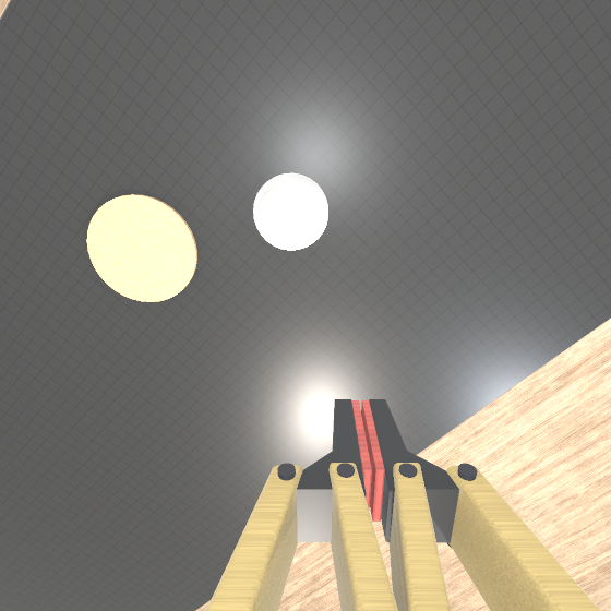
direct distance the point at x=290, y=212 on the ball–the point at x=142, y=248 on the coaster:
15 centimetres
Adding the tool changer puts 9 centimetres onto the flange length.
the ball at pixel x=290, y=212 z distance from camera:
28 centimetres
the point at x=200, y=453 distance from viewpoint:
44 centimetres
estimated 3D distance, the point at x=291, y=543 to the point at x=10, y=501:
53 centimetres
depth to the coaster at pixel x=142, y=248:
35 centimetres
